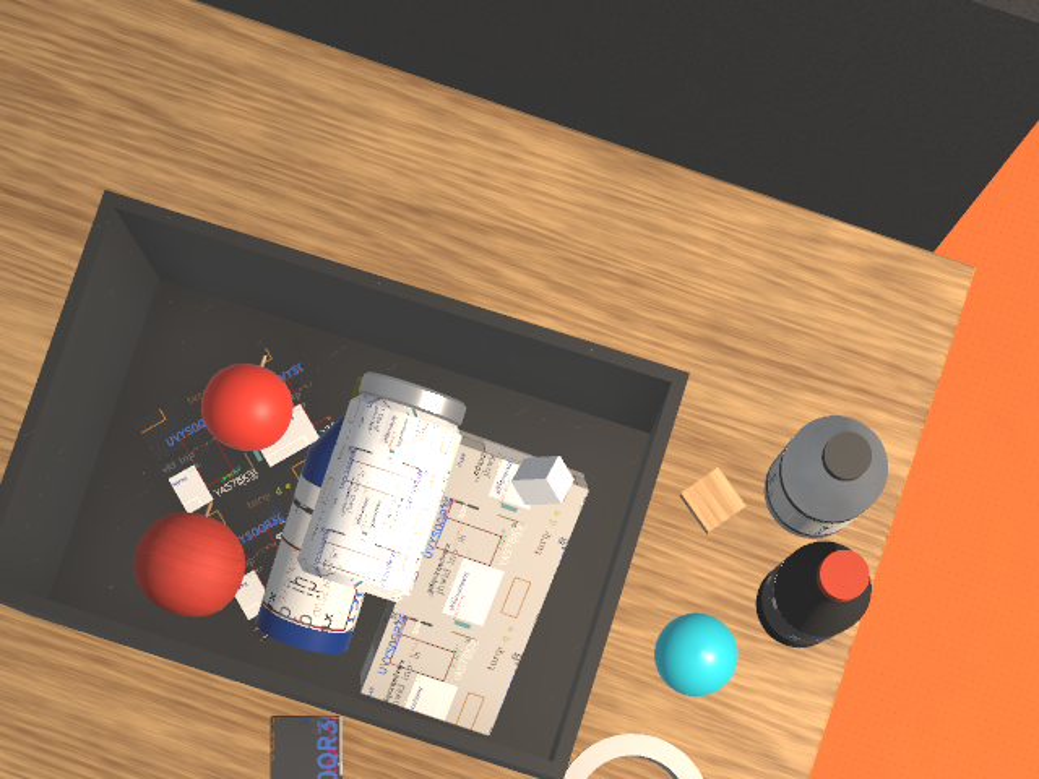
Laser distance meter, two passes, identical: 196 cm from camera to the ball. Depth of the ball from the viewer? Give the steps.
Distance = 196.0 cm (as stated)
Answer: 196.0 cm
